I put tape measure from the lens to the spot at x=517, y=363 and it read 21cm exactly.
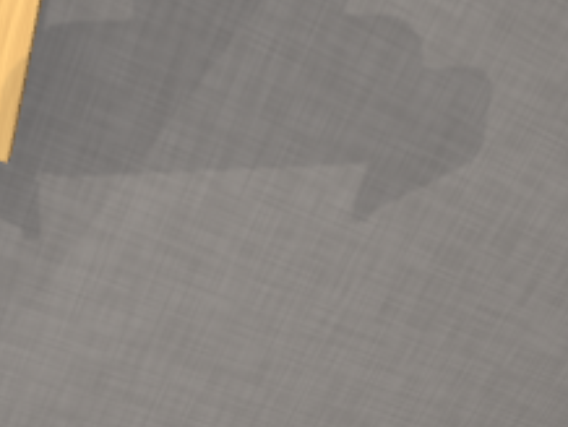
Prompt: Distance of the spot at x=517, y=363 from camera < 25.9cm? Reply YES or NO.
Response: YES

